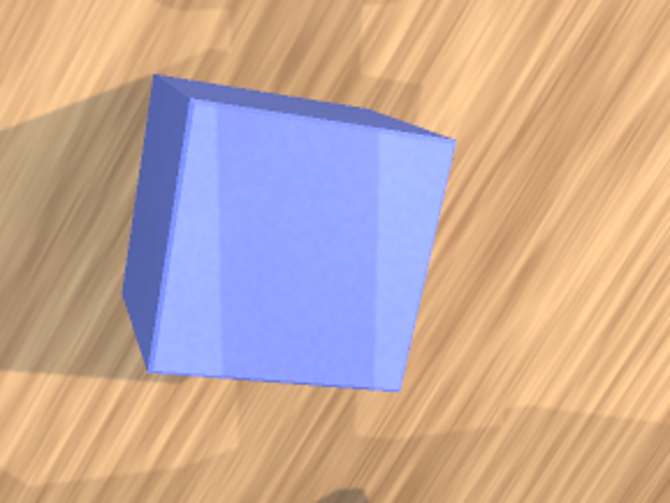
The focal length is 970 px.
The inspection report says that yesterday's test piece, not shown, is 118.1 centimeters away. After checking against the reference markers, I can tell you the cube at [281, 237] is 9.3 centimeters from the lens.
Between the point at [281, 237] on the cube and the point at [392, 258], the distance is 1.2 centimeters.
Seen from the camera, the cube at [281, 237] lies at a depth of 9.3 centimeters.
